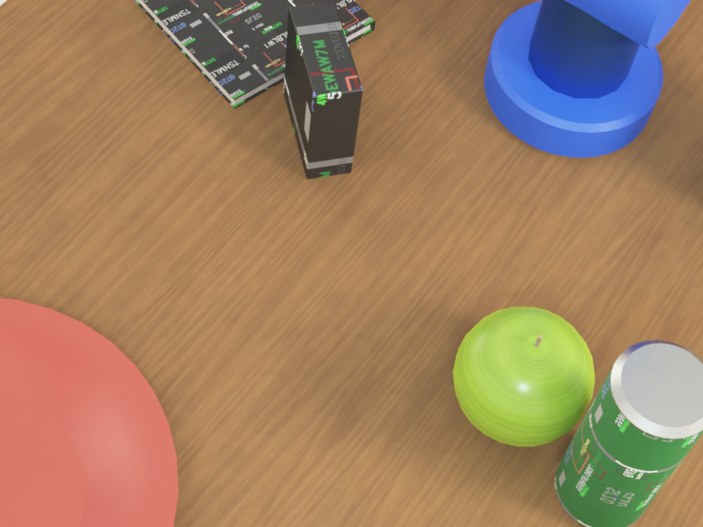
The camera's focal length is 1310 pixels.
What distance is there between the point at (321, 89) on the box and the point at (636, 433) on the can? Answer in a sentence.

A straight line from the point at (321, 89) on the box to the point at (636, 433) on the can would be 280mm long.

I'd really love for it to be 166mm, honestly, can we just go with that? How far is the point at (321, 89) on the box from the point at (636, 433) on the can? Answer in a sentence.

Going straight from the point at (321, 89) on the box to the point at (636, 433) on the can covers 280mm.

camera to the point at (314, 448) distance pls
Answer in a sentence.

In camera coordinates, the point at (314, 448) has a depth of 742mm.

